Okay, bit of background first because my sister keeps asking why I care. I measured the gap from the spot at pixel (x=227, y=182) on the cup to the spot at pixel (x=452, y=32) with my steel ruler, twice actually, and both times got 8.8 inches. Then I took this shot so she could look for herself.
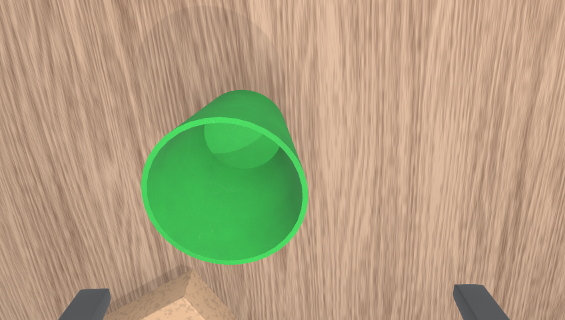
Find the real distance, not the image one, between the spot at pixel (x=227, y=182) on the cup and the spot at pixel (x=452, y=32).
8.8 inches.
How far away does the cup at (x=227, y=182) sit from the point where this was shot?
About 15.5 inches.
